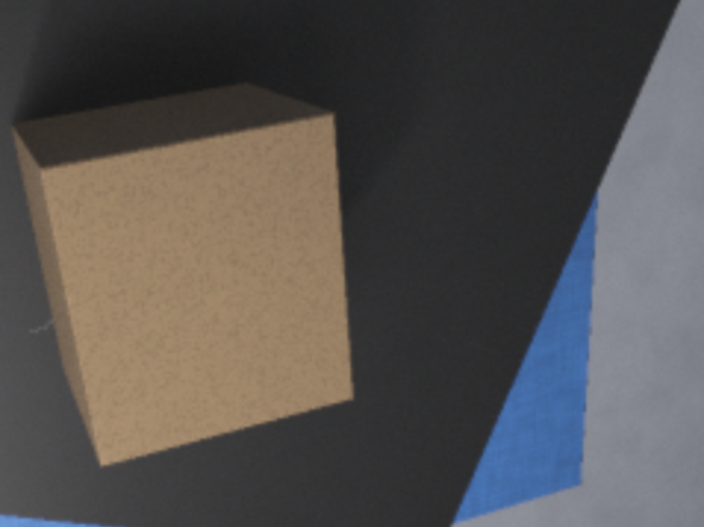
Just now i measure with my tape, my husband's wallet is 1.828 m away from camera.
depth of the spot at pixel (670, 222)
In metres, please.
Roughly 1.441 m from the viewpoint.
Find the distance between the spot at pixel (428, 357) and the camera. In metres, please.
Estimated at 0.511 m.
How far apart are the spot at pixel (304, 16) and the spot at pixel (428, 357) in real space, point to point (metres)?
Roughly 0.198 m in a straight line.
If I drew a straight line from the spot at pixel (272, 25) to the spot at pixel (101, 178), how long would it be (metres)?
Roughly 0.146 m.
